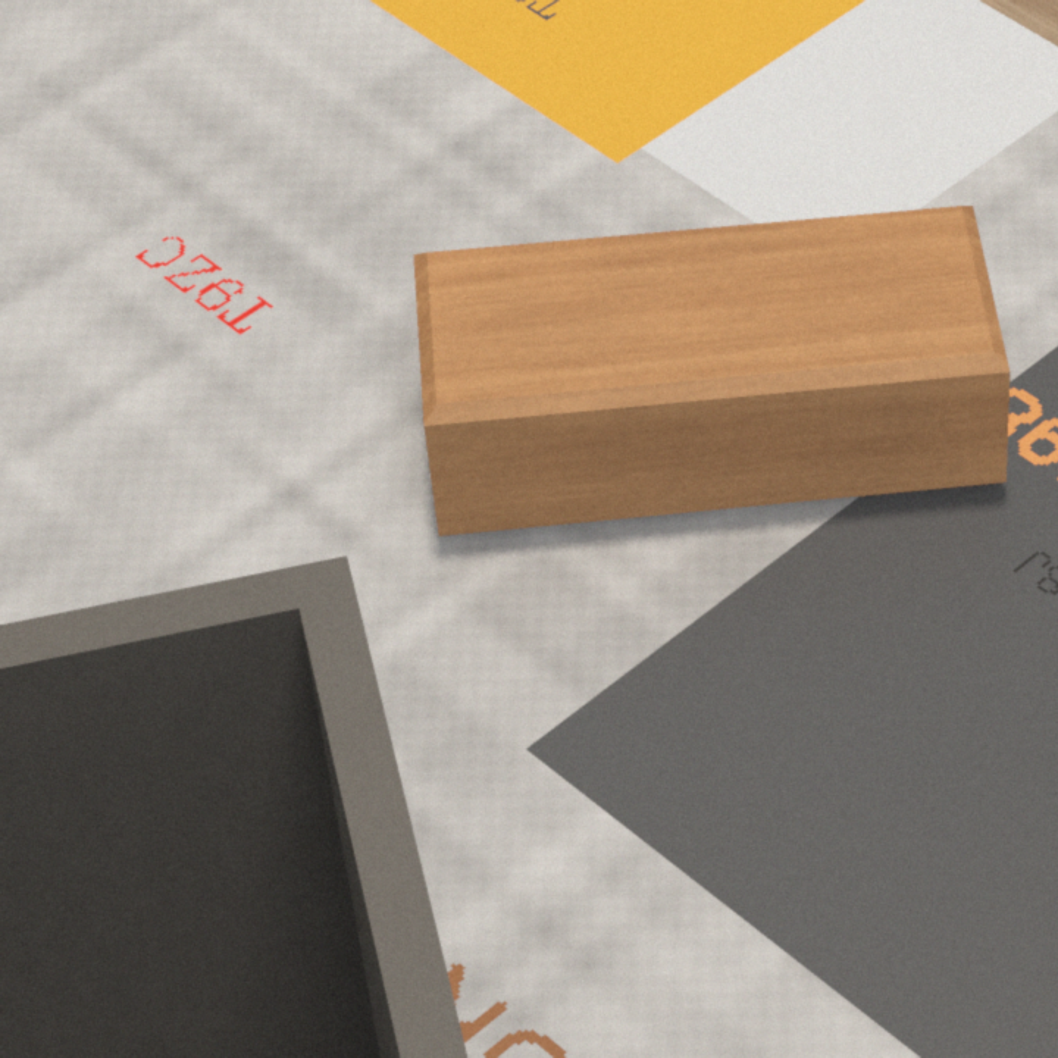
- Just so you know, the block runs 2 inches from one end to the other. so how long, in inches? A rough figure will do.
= 2
